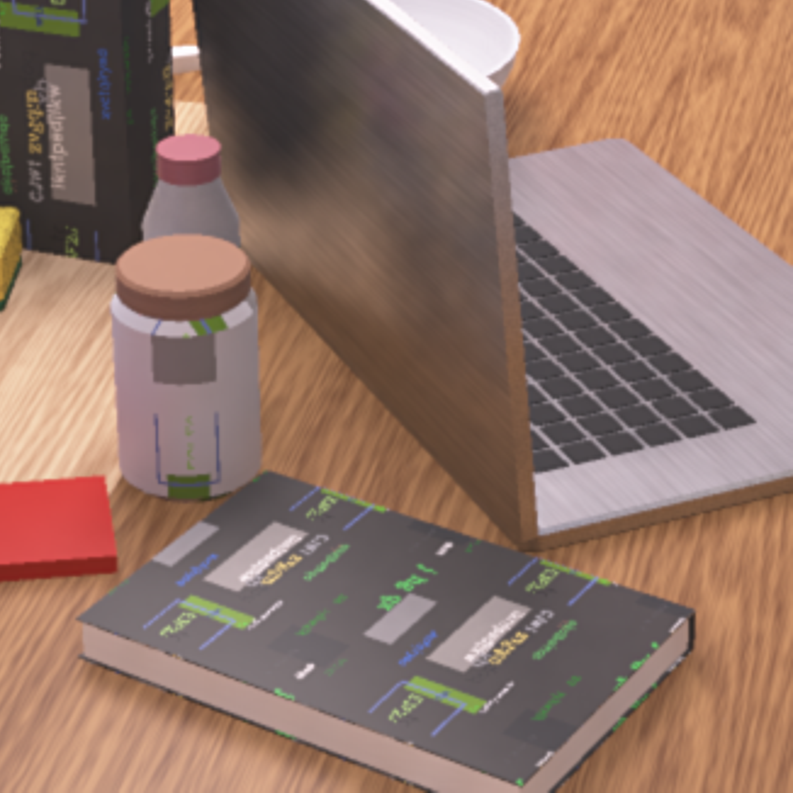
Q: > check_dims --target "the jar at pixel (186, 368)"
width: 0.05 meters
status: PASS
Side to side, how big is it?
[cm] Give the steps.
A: Real size ≈ 5.0 cm (as stated)
No estimate is needed, so the answer is 5.0 cm.
